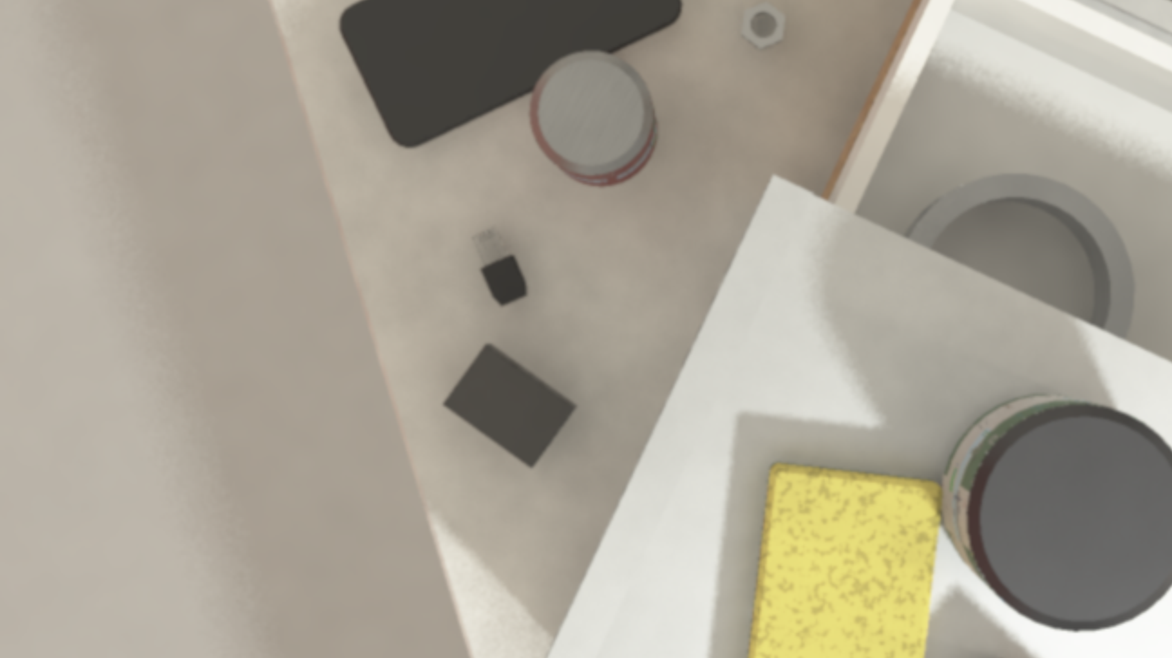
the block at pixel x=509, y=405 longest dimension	0.05 metres
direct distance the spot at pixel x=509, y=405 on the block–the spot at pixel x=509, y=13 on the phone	0.18 metres
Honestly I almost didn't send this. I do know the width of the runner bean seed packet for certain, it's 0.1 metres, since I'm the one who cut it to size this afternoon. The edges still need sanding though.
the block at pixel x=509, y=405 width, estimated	0.04 metres
